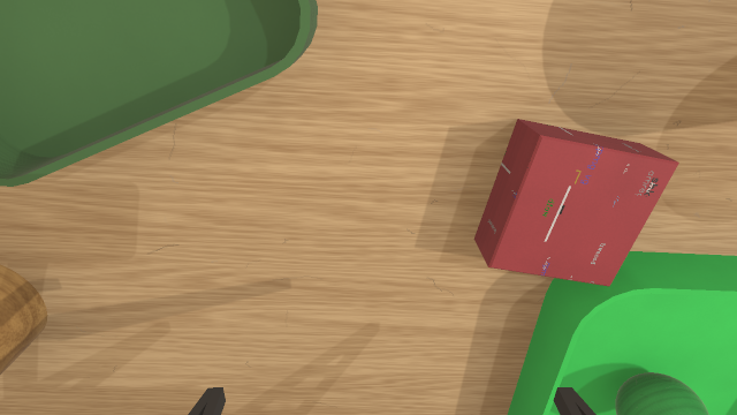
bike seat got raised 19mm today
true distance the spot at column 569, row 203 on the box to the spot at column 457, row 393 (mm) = 146
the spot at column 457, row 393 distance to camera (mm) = 250
